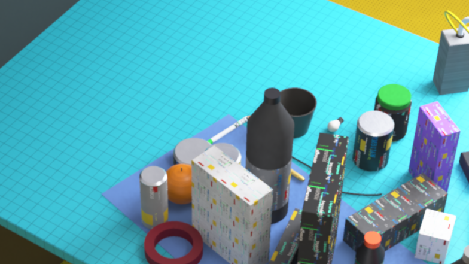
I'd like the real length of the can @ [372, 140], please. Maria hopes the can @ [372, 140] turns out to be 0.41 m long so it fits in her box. 0.13 m
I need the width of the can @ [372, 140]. 0.07 m
